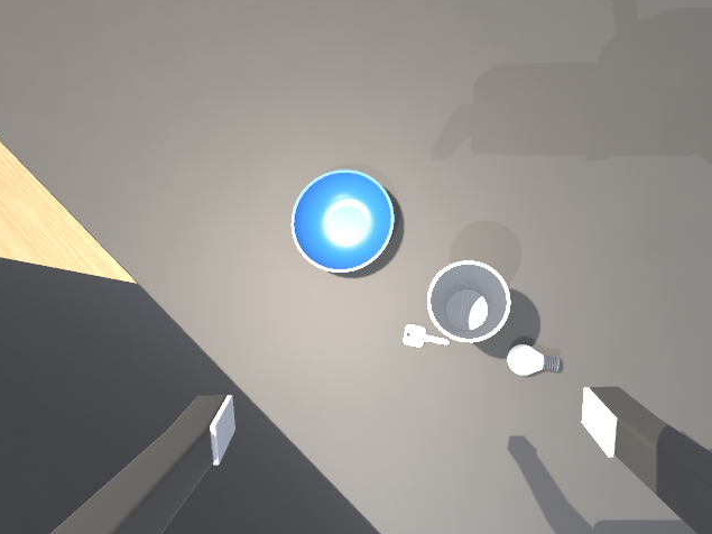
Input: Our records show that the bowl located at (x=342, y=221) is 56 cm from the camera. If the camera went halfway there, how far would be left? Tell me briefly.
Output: Going by the figure you gave, it's 28 cm.
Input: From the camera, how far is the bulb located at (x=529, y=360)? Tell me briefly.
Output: 48.1 cm.
